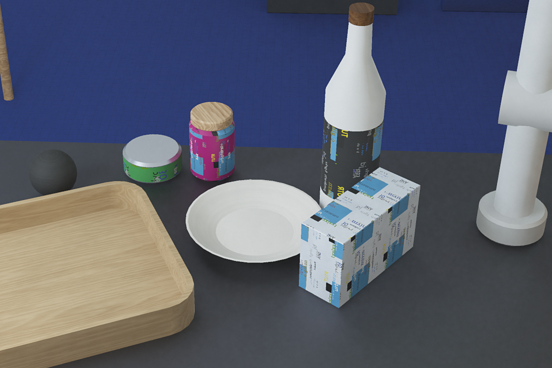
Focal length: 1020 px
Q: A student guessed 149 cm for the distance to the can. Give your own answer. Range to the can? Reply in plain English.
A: Looks like 144 cm.
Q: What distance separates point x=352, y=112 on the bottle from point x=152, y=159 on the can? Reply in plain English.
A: Around 32 cm.
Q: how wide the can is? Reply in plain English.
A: It's about 8 cm across.
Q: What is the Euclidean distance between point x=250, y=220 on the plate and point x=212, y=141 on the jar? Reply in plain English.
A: Estimated: 13 cm.
